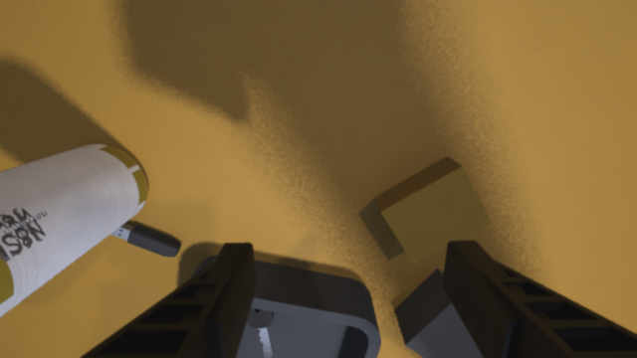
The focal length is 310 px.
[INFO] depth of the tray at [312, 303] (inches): 8
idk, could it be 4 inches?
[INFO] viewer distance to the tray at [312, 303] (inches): 8
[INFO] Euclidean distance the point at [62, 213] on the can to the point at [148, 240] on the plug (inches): 3
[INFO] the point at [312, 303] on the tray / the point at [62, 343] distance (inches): 9
